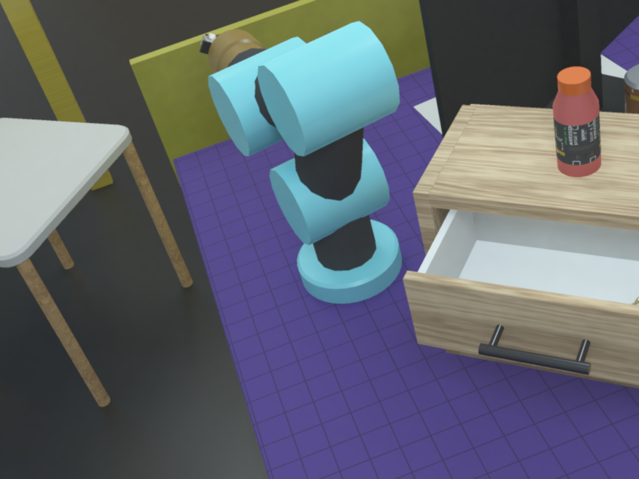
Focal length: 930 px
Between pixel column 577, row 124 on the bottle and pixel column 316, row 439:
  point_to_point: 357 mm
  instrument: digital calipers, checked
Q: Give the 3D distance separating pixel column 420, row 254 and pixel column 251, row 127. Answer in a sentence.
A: It comes to 252 mm.
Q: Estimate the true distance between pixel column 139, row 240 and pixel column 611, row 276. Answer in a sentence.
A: I get 1341 mm.
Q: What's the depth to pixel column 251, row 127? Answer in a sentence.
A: The depth is 835 mm.
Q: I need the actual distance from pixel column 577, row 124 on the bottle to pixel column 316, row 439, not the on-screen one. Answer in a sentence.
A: It's 357 mm.
